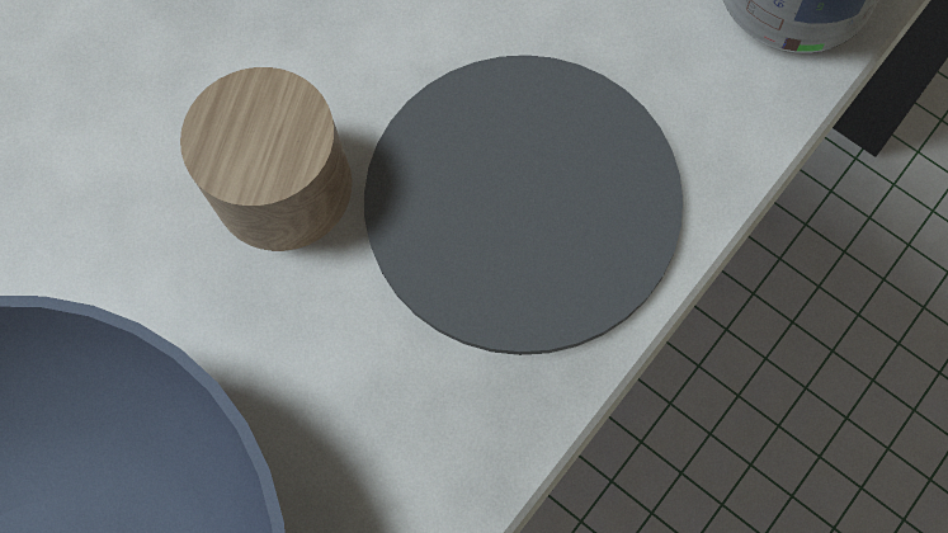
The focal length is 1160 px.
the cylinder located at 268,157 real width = 41mm
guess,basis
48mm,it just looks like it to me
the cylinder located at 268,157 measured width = 41mm
